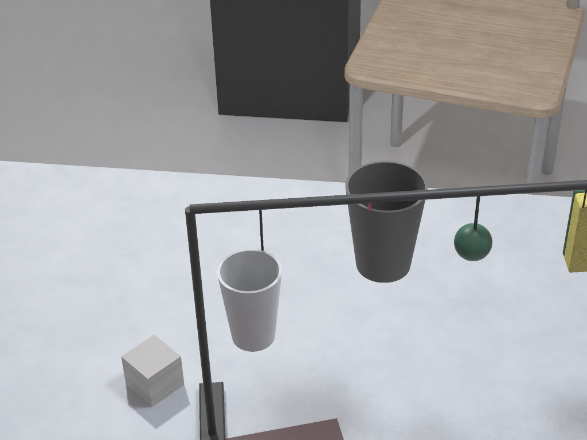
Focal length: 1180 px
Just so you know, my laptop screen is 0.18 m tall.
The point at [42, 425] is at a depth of 1.43 m.
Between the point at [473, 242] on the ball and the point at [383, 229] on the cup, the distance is 0.09 m.
